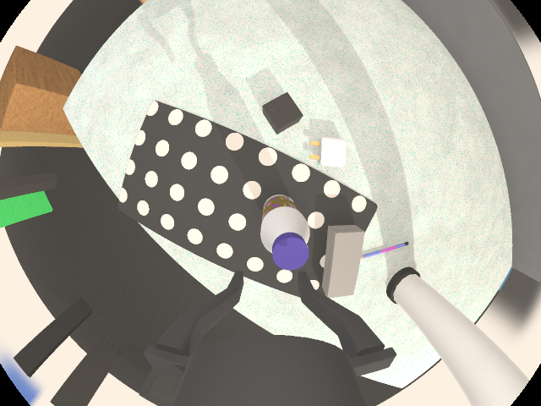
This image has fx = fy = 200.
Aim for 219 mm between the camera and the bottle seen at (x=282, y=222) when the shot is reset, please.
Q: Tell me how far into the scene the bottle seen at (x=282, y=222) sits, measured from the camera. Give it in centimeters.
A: about 18.3 cm
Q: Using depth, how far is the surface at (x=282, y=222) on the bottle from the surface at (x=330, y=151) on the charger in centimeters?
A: about 16 cm
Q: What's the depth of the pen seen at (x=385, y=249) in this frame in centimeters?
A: about 33.4 cm
